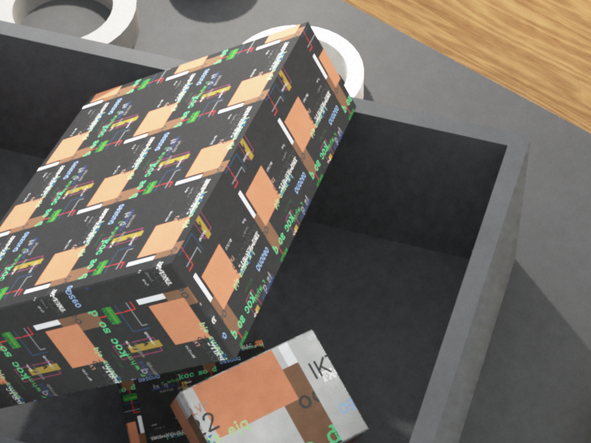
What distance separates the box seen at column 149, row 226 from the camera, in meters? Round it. Somewhere near 0.76 metres.
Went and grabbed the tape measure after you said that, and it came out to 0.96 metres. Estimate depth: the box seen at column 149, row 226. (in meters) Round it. You said it's 0.96 metres.
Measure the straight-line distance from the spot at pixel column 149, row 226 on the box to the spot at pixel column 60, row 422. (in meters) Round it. I get 0.27 metres.
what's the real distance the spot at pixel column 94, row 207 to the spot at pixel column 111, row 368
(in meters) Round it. I get 0.12 metres.
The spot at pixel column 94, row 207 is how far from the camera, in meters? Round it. Depth: 1.03 metres.
